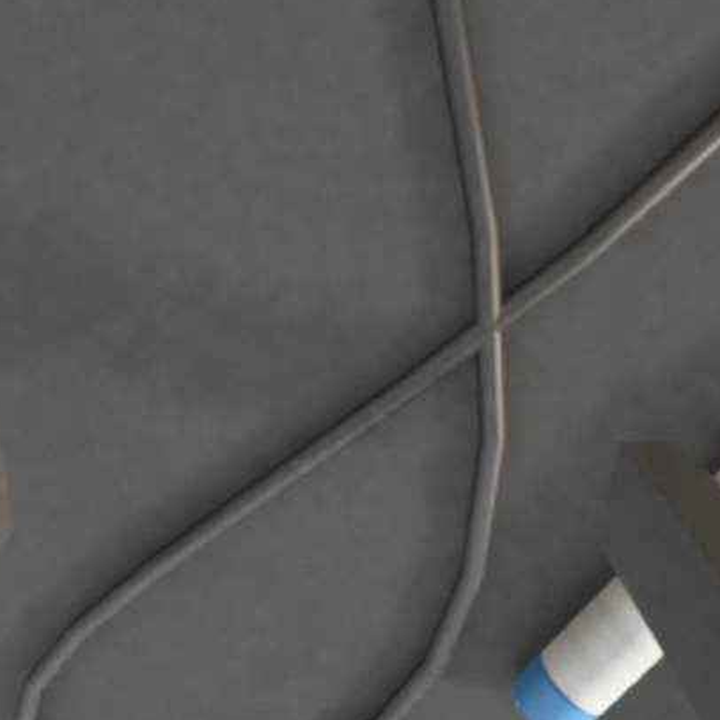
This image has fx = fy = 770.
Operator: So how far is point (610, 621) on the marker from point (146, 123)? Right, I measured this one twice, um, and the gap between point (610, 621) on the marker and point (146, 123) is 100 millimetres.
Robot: 100 millimetres
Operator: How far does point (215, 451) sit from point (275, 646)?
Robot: 38 millimetres
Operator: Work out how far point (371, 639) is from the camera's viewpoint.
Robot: 131 millimetres
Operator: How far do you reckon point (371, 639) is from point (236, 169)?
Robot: 81 millimetres
